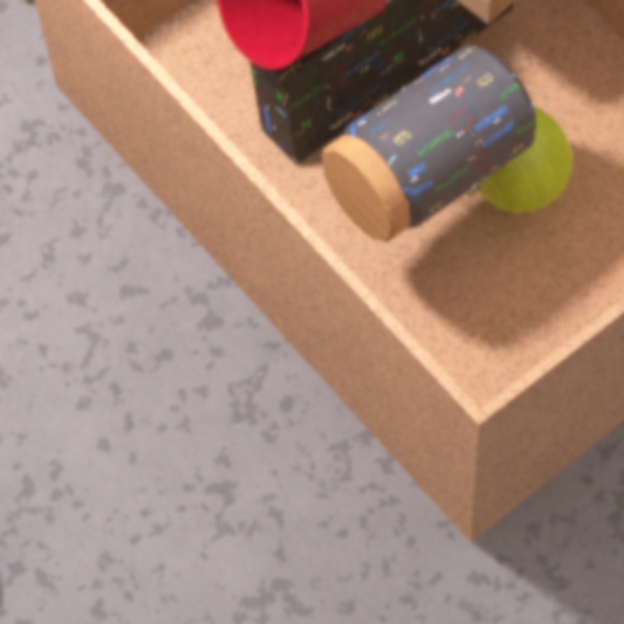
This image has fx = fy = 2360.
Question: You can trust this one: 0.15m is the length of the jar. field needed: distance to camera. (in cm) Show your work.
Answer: Physical span = 15.0 cm, as given
Edge pixels: (340, 206), (519, 80)
Span in the image = √((519 - 340)² + (206 - 80)²) = 219 px
Depth = focal length · physical span / span in the image = 2360 · 15.0 / 219 = 161.6 cm
